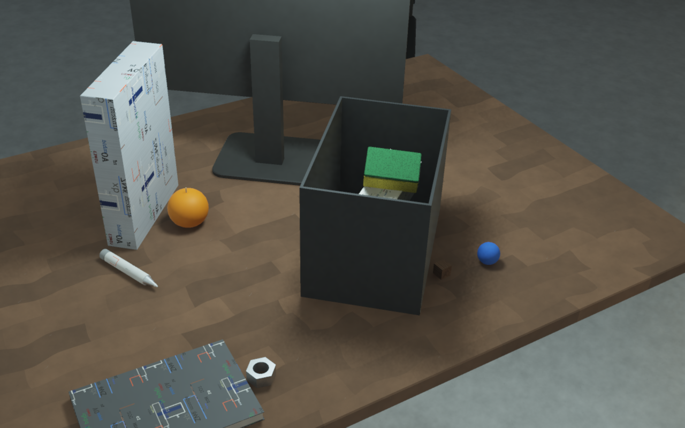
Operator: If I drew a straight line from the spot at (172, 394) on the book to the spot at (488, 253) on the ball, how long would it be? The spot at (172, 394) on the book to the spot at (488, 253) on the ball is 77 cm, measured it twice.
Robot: 77 cm
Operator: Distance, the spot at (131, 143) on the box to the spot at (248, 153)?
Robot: 48.8 cm
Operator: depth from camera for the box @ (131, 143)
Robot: 179.6 cm
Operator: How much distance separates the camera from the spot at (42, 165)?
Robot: 219.1 cm
